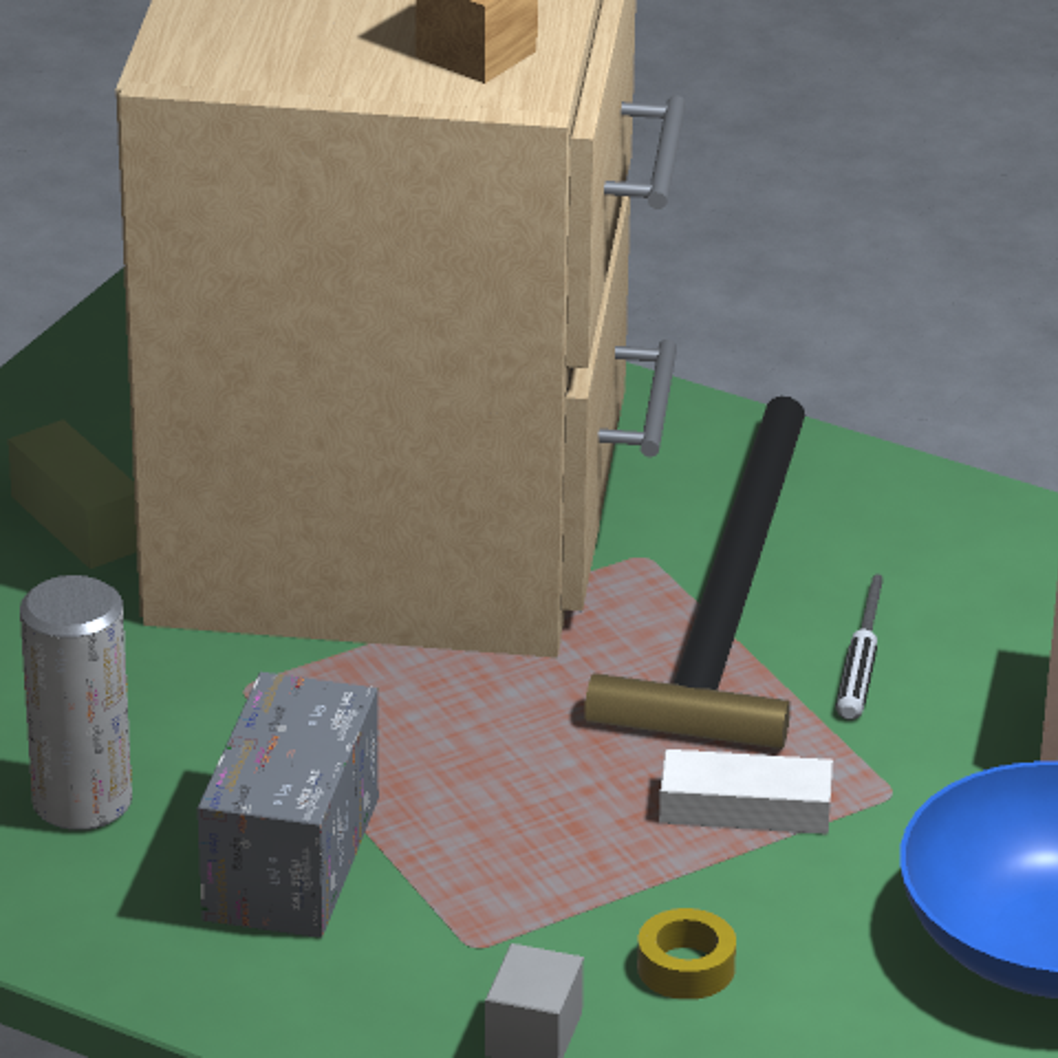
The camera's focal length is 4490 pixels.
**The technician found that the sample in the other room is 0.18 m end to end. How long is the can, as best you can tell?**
Approx. 0.14 m.

